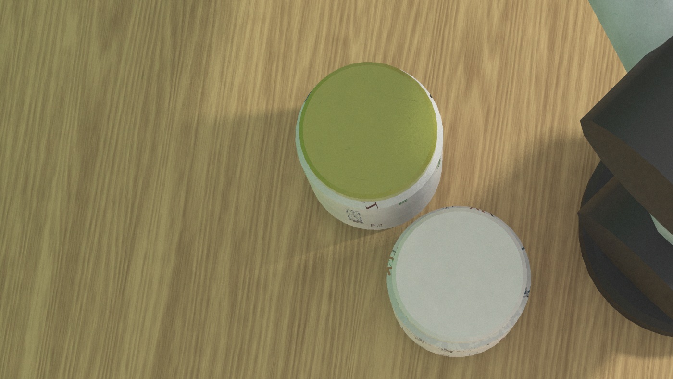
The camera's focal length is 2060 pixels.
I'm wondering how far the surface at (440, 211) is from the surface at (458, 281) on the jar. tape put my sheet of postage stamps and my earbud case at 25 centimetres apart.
3.5 centimetres
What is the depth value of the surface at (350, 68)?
100.3 centimetres
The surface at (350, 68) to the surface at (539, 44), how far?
16.2 centimetres
